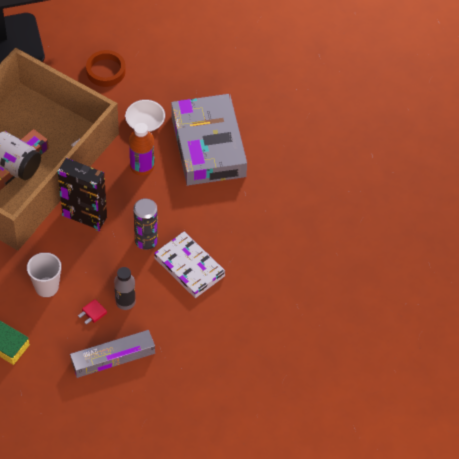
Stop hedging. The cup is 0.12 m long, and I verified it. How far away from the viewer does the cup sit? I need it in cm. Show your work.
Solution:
True span = 12.0 cm (given)
Endpoints: (44, 253), (44, 296)
Span in the image = 296 - 253 = 43 px
Focal length ≈ 1650 px
Depth = focal length × true span / span in the image = 1650 × 12.0 / 43 = 460.5 cm
